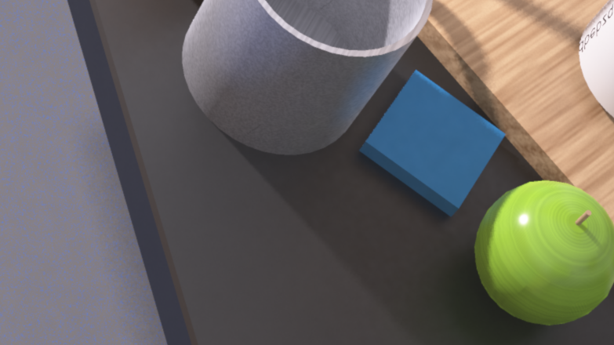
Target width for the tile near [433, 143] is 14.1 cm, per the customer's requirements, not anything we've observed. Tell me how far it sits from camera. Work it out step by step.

Real size ≈ 5.2 cm
Edge pixels: (387, 110), (478, 175)
Size in pixels = √((478 − 387)² + (175 − 110)²) = 112 px
Focal length ≈ 1820 px
Distance from the camera = focal length × real size ÷ size in pixels = 1820 × 5.2 ÷ 112 = 84.5 cm
